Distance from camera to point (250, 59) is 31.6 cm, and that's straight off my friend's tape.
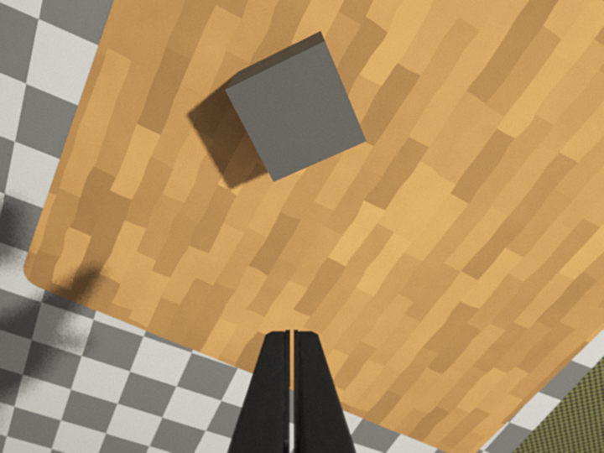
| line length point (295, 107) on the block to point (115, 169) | 15.4 cm. |
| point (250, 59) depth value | 31.6 cm. |
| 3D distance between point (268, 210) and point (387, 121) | 10.7 cm. |
